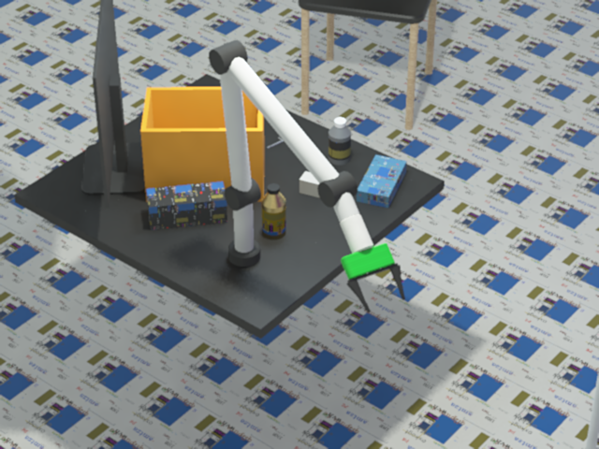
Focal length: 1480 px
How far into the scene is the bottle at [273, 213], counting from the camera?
3.63 m
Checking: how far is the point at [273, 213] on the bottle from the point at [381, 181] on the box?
0.34 m
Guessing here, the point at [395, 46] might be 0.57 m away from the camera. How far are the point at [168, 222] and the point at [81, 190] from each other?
0.28 m
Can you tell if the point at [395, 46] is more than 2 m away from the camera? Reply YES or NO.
YES
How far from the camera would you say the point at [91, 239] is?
3.7 m
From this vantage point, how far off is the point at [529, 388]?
4.23 m
